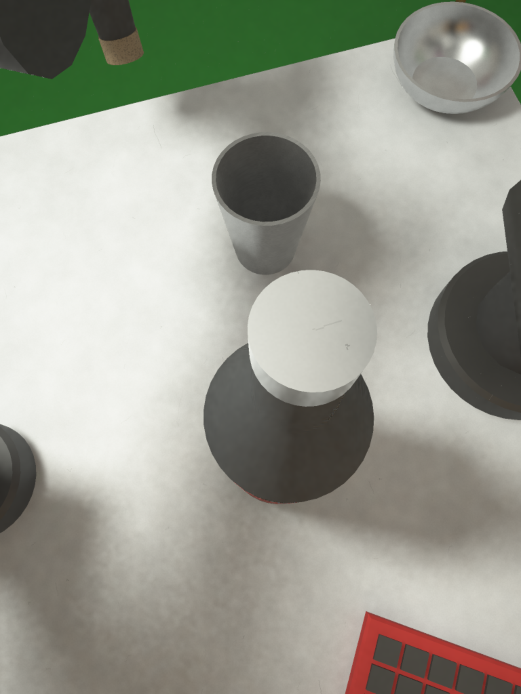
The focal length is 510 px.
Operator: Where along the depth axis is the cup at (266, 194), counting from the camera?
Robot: 430 mm
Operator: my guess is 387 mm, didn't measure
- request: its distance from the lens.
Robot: 430 mm
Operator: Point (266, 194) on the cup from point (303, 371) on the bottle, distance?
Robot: 341 mm
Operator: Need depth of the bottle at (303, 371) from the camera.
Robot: 116 mm
